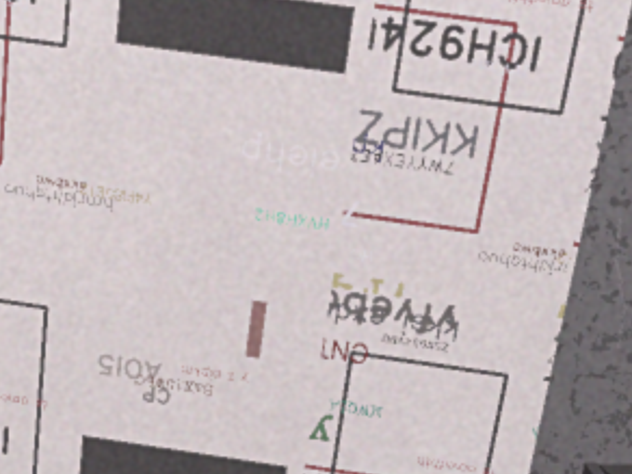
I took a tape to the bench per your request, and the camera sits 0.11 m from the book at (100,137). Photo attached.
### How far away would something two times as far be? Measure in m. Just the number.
0.22

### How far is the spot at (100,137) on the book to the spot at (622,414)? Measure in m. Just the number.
0.09

